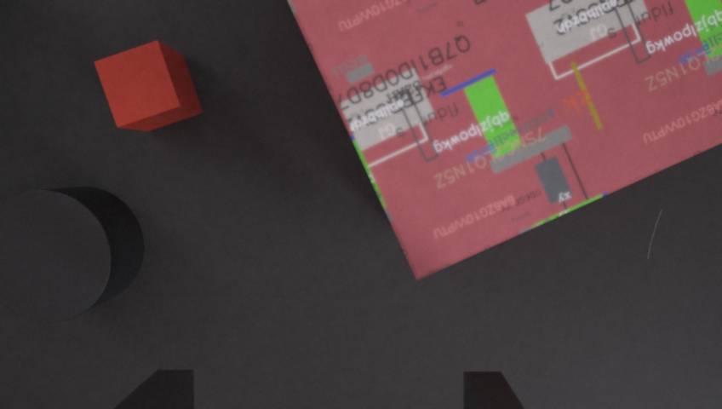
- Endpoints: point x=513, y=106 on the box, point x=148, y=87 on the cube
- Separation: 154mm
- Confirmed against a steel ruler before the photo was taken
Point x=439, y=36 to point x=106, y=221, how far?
166mm
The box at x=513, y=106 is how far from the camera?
141mm
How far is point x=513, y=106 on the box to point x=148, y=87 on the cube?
154mm
